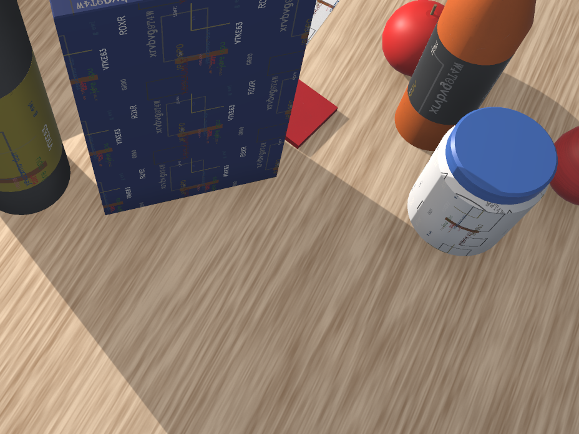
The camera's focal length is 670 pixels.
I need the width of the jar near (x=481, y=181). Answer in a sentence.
The true width of the jar near (x=481, y=181) is 7.8 cm.

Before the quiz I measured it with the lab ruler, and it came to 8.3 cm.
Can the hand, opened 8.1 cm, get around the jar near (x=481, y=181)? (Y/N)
N.

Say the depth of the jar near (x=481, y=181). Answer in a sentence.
In camera coordinates, the jar near (x=481, y=181) has a depth of 48.7 cm.

